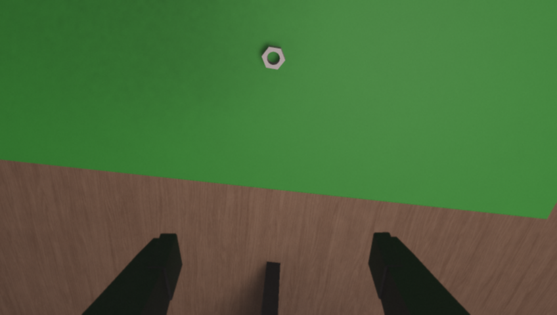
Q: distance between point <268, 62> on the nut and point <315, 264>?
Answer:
around 1352 millimeters
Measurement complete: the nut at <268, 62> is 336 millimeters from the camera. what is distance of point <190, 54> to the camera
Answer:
around 344 millimeters
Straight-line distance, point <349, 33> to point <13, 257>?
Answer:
around 1885 millimeters
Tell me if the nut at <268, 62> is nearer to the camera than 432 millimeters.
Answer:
yes
